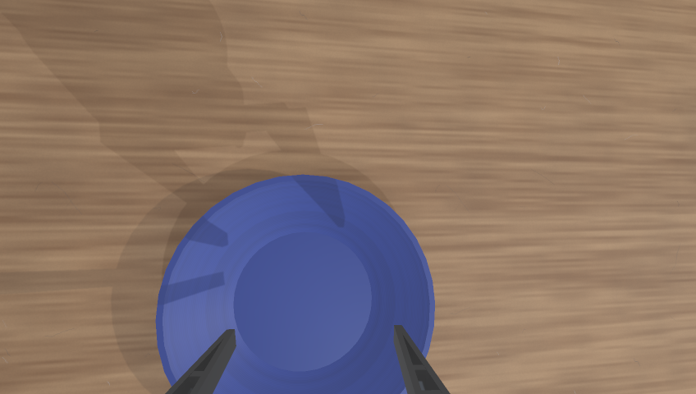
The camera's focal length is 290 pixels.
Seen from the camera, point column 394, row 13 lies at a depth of 18.7 centimeters.
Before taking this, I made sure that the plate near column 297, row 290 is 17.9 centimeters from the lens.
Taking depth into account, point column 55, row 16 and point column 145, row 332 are 19.6 centimeters apart.
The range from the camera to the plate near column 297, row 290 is 17.9 centimeters.
